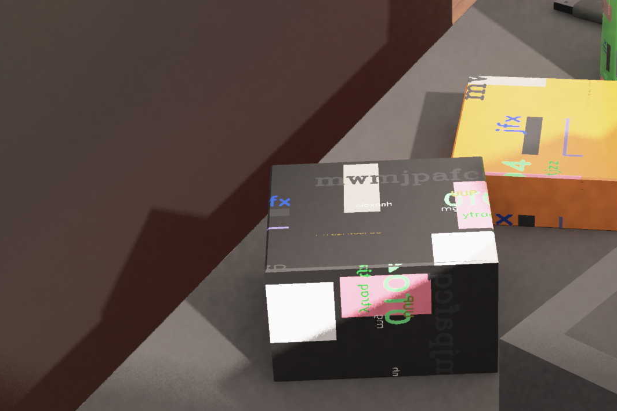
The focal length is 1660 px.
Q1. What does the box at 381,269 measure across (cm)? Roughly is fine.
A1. 8

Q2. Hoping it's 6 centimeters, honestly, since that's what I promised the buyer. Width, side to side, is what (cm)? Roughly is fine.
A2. 8

